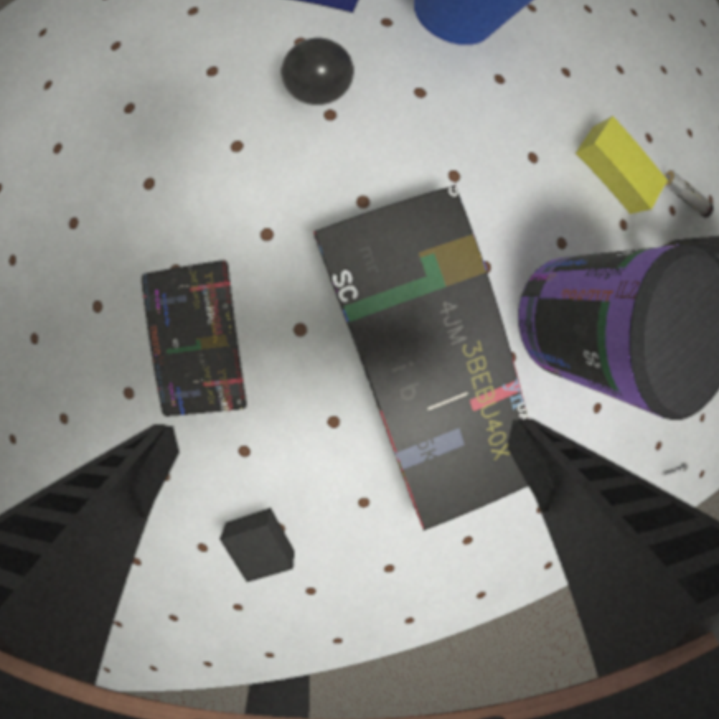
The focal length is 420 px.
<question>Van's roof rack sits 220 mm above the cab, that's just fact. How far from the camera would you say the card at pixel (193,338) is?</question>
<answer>226 mm</answer>
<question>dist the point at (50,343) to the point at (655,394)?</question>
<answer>323 mm</answer>
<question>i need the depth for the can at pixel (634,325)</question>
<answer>135 mm</answer>
